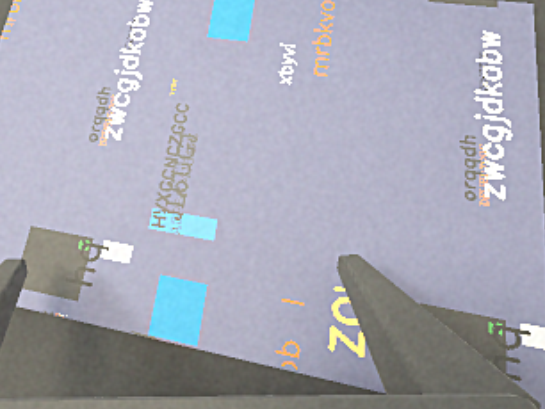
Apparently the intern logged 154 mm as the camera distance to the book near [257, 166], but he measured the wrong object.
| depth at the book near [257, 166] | 187 mm |
